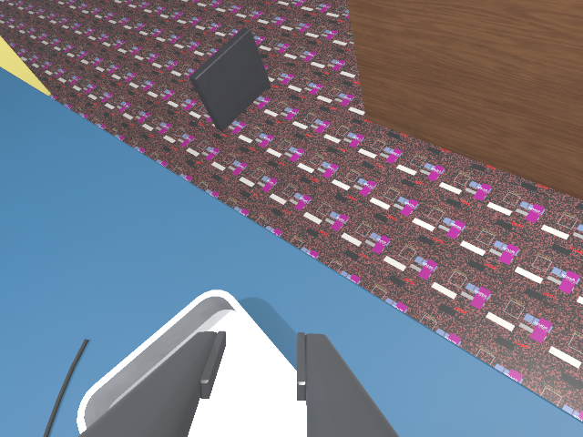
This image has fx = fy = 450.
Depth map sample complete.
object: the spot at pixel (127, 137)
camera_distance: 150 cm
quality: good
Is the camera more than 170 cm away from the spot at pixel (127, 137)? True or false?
false
